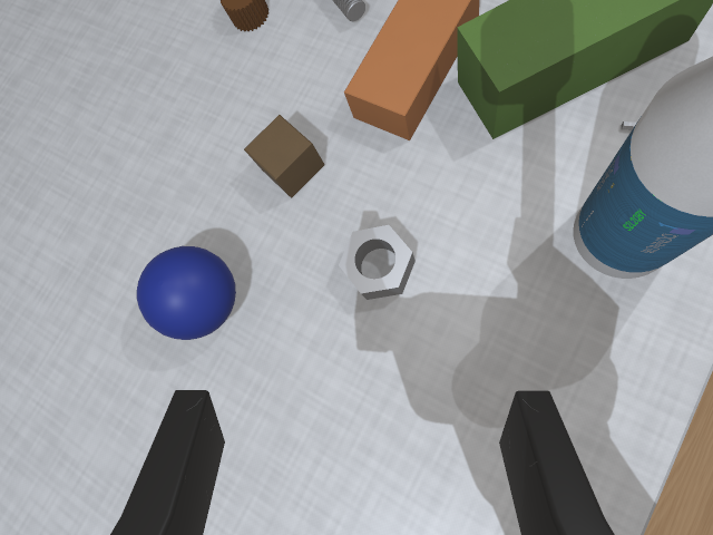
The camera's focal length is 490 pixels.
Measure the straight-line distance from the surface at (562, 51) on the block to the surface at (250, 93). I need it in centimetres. 21.2
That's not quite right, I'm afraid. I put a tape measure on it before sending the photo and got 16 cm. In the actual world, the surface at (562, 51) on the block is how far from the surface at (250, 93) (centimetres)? 16
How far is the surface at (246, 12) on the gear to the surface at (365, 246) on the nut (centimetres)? 15.1
